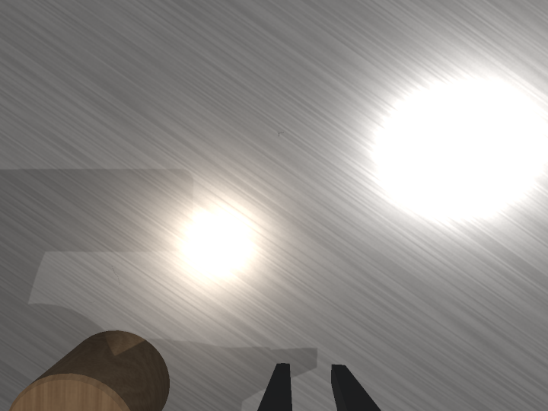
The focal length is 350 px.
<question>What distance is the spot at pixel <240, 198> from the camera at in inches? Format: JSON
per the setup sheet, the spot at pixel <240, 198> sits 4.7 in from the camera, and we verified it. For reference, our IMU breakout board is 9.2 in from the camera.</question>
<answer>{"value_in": 4.7}</answer>
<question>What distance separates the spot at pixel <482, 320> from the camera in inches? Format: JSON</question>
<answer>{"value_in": 4.8}</answer>
